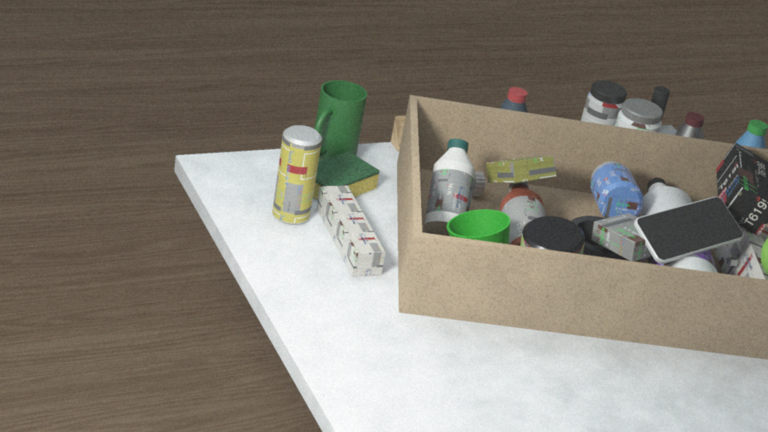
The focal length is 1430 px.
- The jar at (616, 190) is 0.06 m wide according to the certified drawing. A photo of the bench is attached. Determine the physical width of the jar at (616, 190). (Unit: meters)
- 0.06 m
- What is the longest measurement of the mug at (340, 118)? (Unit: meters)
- 0.11 m
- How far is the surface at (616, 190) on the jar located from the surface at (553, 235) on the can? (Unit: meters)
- 0.17 m
